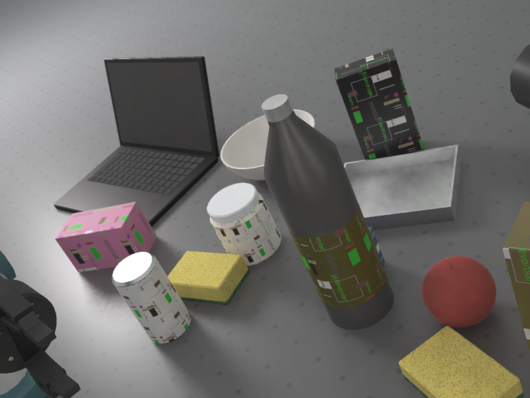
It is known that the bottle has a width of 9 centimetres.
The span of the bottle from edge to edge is 9 centimetres.
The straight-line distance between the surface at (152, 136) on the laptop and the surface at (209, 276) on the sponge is 56 centimetres.
